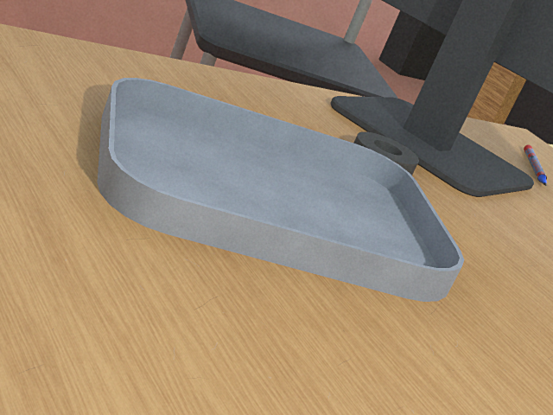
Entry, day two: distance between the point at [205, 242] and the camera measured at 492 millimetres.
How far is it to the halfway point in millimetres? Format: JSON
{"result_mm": 246}
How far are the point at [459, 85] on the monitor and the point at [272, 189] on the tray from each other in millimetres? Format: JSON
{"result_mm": 259}
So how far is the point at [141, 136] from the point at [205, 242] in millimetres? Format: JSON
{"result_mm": 123}
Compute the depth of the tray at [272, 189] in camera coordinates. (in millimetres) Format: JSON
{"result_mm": 589}
